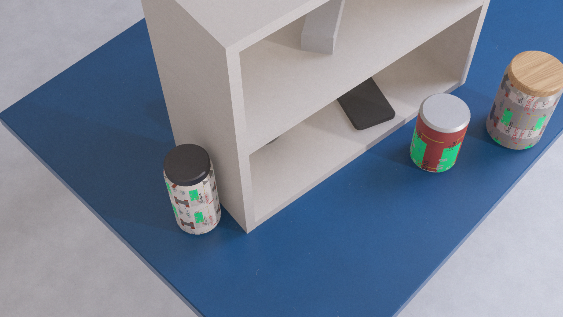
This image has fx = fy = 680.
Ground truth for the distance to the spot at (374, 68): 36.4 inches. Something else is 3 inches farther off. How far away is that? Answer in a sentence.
That would be 39.4 inches.

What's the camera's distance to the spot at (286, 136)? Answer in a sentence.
The camera is 42.8 inches from the spot at (286, 136).

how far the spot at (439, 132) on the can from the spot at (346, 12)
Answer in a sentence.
It comes to 8.6 inches.

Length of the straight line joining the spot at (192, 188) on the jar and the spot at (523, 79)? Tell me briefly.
Straight line: 19.6 inches.

